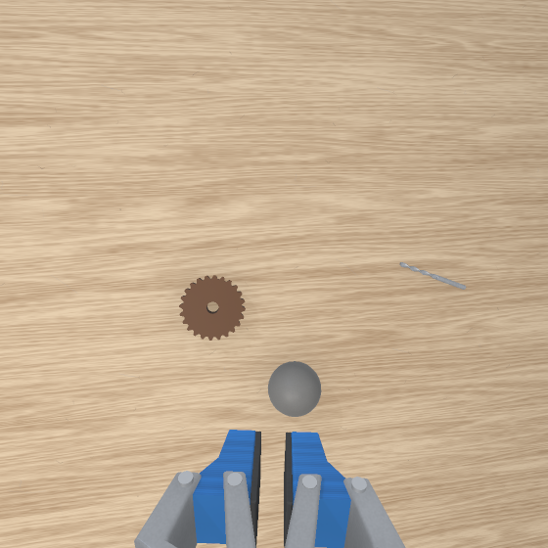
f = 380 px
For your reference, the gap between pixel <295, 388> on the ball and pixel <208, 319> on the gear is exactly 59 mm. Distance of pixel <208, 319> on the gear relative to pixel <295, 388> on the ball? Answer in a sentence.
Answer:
The straight-line distance between pixel <295, 388> on the ball and pixel <208, 319> on the gear is 59 mm.
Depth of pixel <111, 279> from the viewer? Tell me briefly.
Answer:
The camera sees pixel <111, 279> at a depth of 211 mm.
